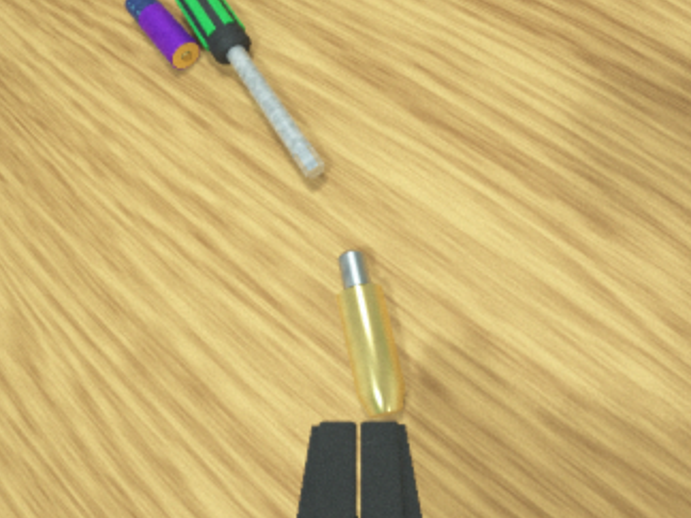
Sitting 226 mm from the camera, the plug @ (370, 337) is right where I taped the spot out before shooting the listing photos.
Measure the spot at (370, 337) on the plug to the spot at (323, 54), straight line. 132 mm
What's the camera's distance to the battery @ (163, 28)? 297 mm
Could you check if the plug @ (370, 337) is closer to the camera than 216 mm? no
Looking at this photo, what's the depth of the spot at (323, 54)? 287 mm
